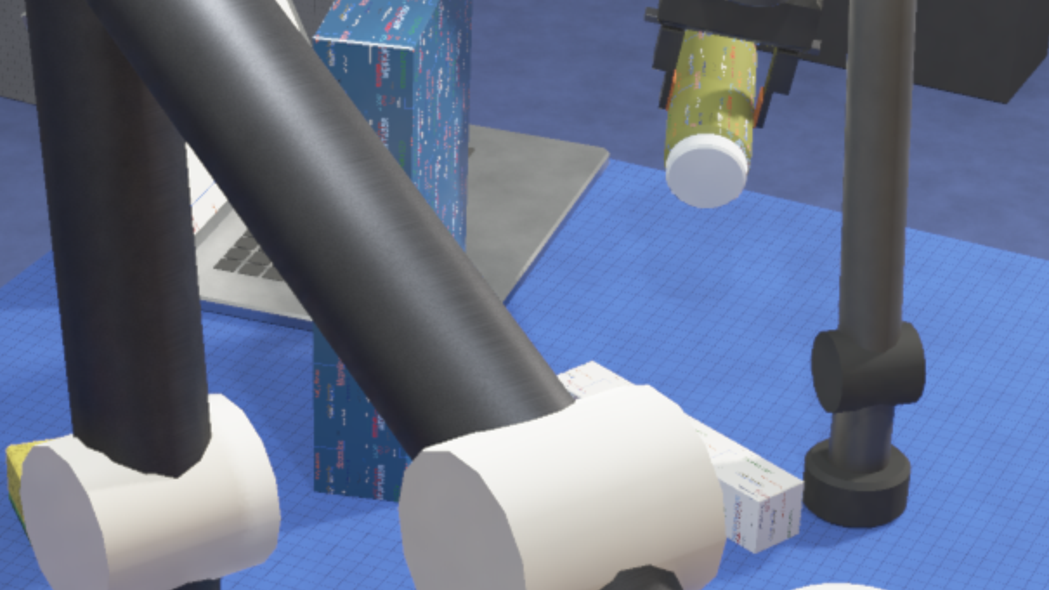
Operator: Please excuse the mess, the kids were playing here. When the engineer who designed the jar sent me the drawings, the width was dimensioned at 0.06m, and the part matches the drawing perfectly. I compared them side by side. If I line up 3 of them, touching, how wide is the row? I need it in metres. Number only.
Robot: 0.18
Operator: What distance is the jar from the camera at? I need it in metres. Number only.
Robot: 2.35
